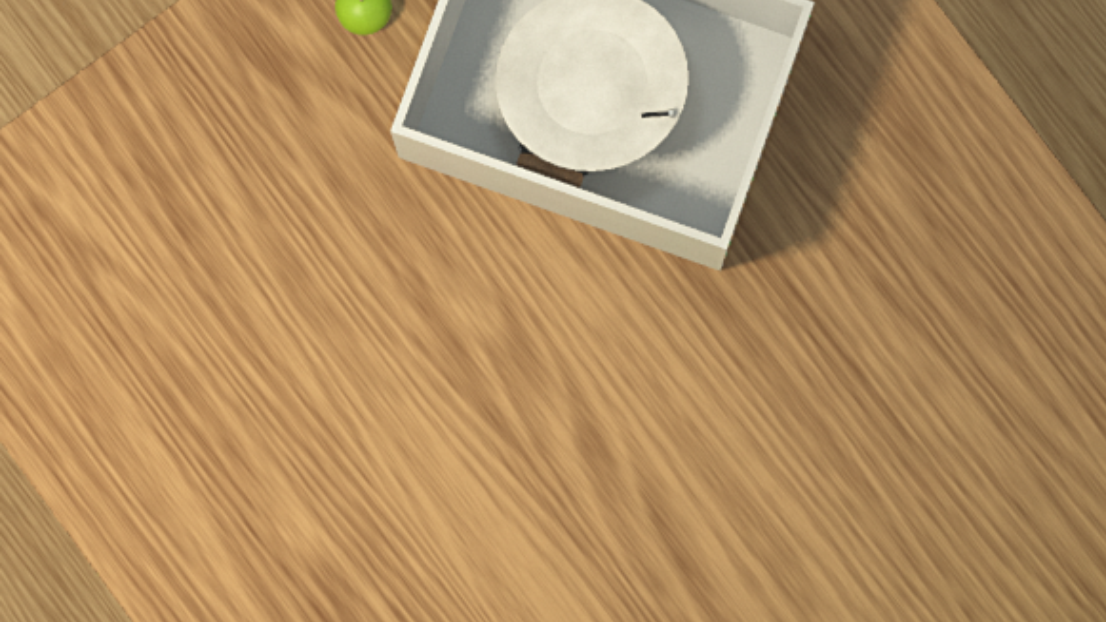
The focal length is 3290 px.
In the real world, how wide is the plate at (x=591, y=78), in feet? roughly 0.7ft
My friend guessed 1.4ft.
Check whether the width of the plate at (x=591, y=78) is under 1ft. yes
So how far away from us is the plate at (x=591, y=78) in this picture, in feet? roughly 12.4ft
